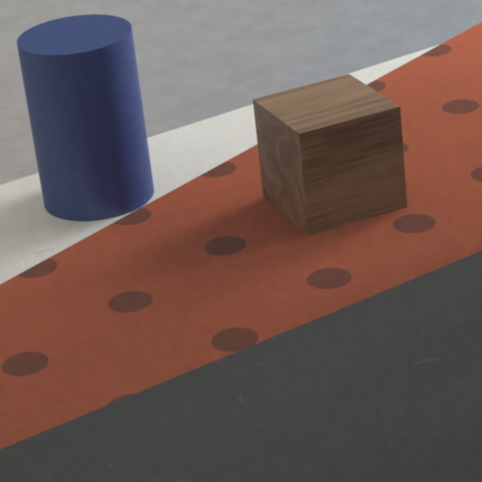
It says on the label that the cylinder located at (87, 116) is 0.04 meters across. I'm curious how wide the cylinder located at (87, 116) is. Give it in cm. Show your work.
Physical size = 4.0 cm (given)
There's nothing to calculate: the width is 4.0 cm.
